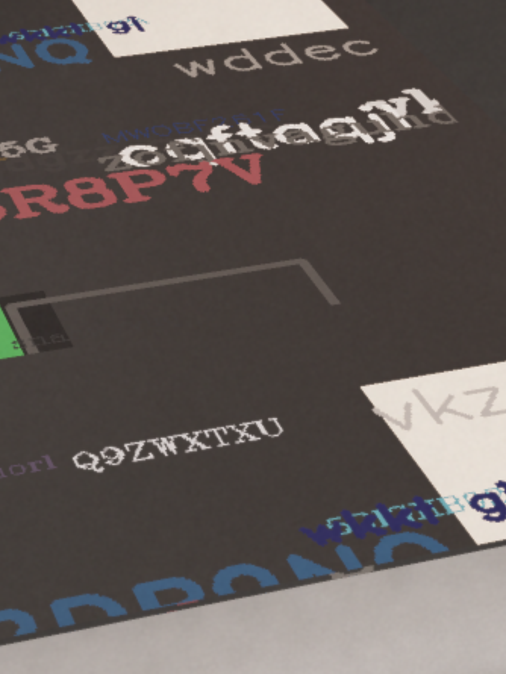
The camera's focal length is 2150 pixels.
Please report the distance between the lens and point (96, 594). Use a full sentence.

The camera is separated from point (96, 594) by 25.1 centimetres.

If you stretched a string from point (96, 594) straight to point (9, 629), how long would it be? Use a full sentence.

In the real scene, point (96, 594) and point (9, 629) are separated by 1.2 centimetres, point to point.

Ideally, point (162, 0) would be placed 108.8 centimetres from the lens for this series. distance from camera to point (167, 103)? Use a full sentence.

Along the camera's viewing axis, point (167, 103) is 36.7 centimetres out.

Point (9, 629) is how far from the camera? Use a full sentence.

The z-distance from the camera to point (9, 629) is 24.5 centimetres.

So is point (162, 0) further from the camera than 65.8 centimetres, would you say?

no

